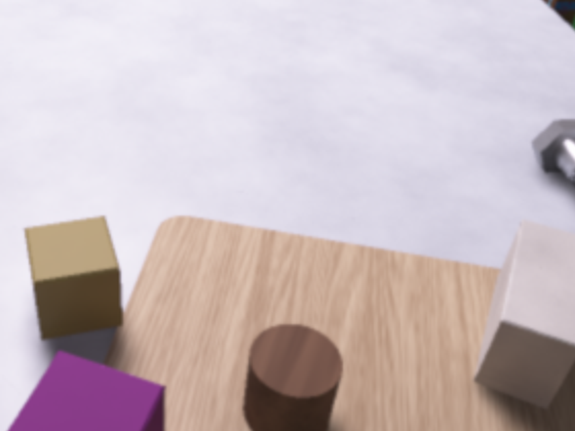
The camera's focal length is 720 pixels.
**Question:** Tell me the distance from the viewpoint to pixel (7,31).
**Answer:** about 55.3 centimeters

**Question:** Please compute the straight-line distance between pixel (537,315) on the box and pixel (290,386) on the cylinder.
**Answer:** about 10.9 centimeters

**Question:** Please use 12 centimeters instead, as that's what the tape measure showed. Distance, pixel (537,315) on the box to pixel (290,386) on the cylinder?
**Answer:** 12 centimeters

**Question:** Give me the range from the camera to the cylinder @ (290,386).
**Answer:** about 30.8 centimeters

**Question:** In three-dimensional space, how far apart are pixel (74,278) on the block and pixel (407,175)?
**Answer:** about 25.2 centimeters

